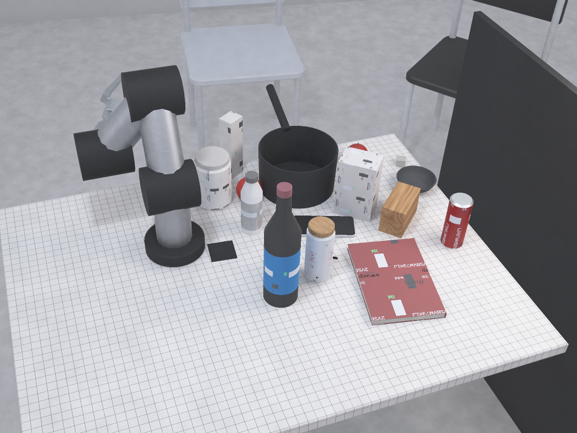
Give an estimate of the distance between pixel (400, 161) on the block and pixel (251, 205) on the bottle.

Around 0.49 m.

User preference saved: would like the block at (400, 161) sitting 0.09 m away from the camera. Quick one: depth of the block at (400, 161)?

Around 1.95 m.

